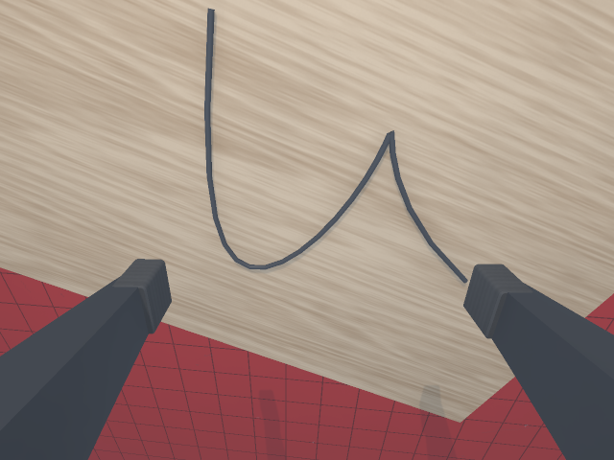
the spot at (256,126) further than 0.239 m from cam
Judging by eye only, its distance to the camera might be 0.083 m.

nope

